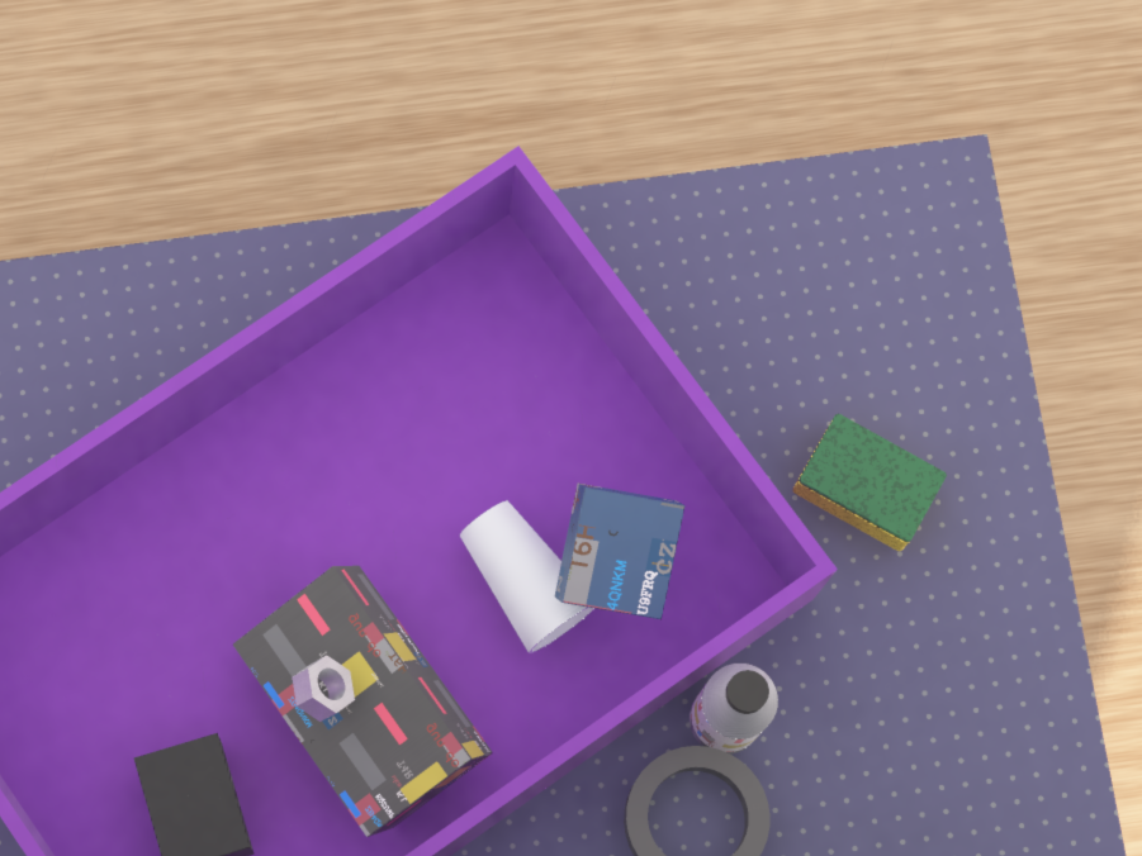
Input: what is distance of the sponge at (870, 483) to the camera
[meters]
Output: It's about 2.11 meters away.
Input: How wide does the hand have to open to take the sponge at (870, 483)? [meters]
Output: I'd estimate 0.1 meters.
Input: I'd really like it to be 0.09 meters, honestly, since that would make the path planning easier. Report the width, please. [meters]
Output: 0.1 meters, roughly.
